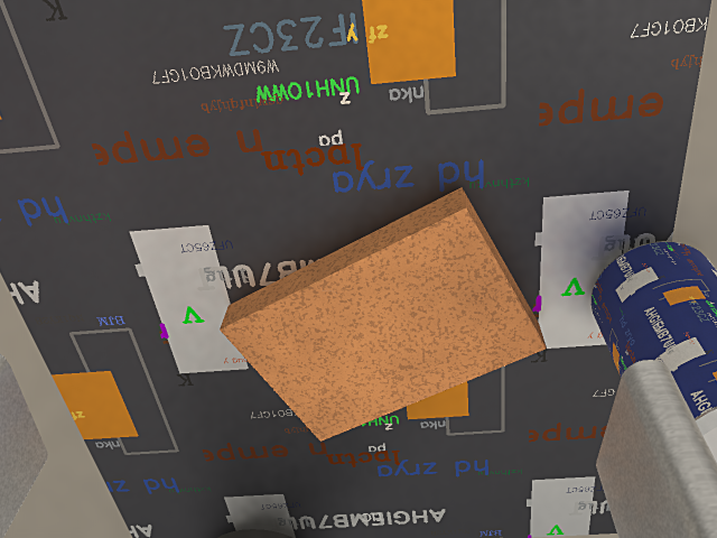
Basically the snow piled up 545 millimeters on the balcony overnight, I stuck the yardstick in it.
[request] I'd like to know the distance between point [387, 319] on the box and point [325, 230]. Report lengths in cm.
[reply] 5.7
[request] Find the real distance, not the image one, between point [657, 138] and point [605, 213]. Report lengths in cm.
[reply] 4.4
